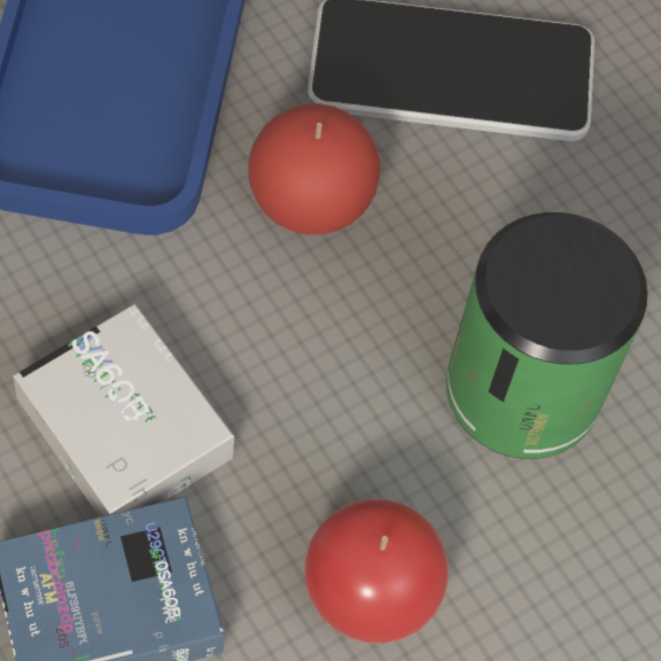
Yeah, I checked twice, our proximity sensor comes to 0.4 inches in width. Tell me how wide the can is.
2.8 inches
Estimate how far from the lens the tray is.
39.6 inches
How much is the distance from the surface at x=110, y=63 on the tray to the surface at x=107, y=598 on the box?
11.8 inches
